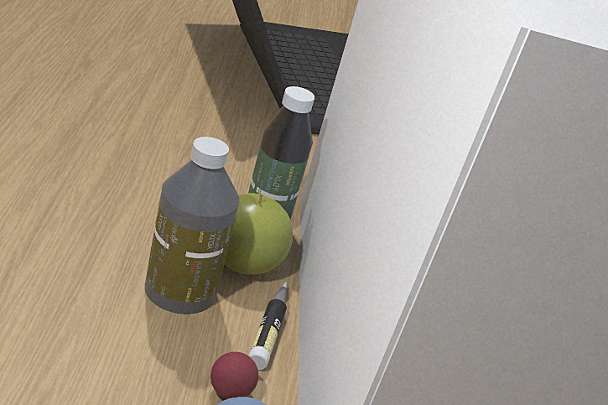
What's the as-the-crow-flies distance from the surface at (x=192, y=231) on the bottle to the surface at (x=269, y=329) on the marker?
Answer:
around 115 mm
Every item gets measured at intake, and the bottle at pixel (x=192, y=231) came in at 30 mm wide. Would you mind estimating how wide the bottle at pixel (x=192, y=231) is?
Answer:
30 mm
